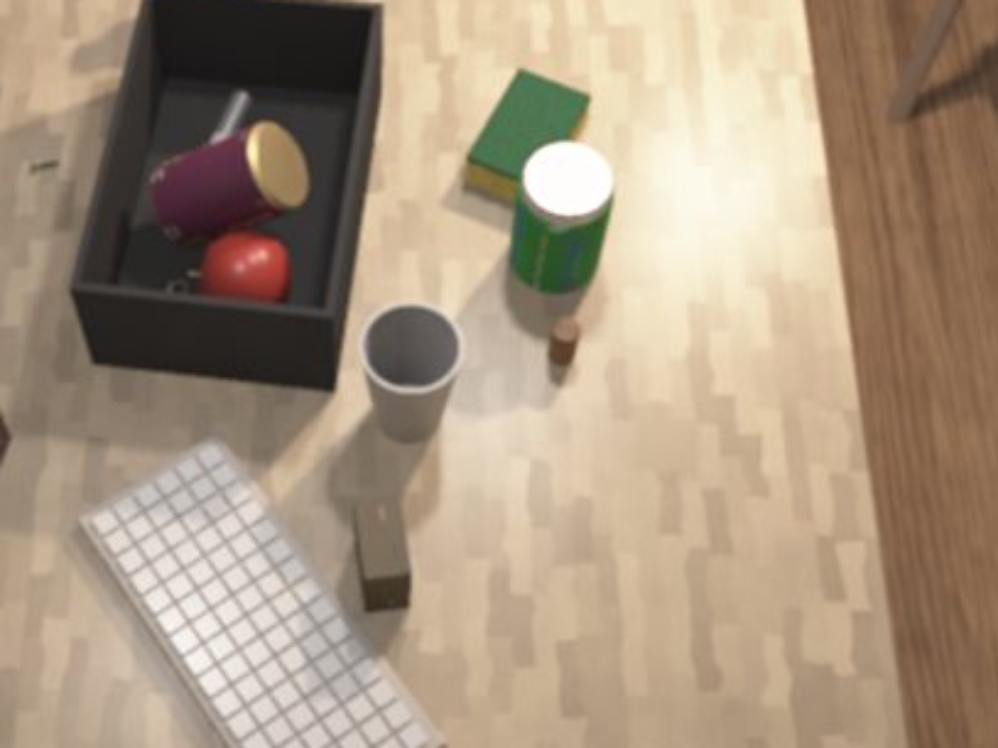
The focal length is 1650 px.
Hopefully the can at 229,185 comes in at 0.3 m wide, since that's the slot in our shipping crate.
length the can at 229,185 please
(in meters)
~0.13 m
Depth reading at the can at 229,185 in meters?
~1.28 m
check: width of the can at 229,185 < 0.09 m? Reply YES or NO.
YES
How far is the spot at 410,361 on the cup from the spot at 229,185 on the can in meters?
~0.2 m
